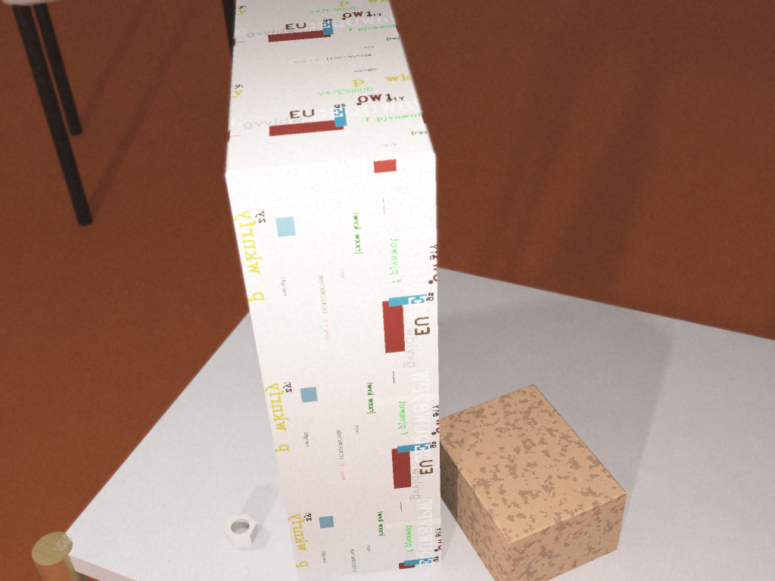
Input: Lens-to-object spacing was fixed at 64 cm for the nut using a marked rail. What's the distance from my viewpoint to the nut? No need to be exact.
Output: 64 cm
